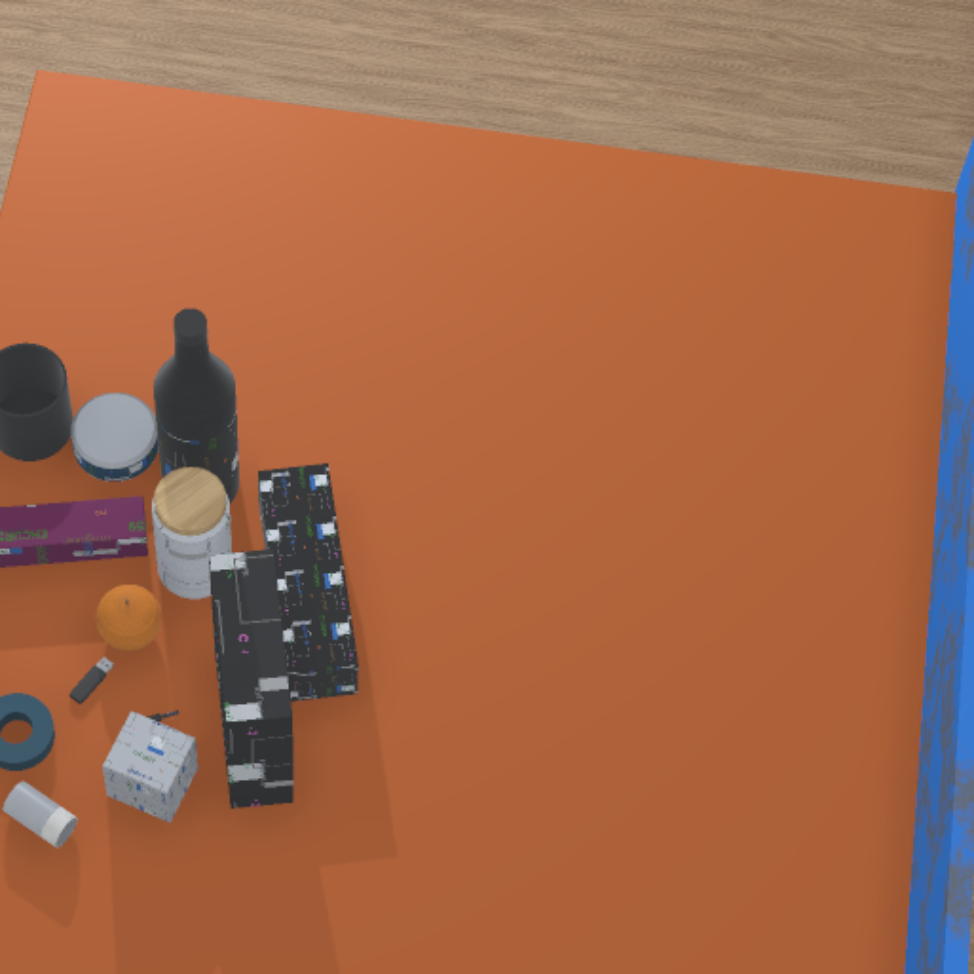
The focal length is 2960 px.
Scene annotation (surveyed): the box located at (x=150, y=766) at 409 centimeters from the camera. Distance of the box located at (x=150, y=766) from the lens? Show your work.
Depth ≈ 409.0 cm (from the question)
Answer: 409.0 cm
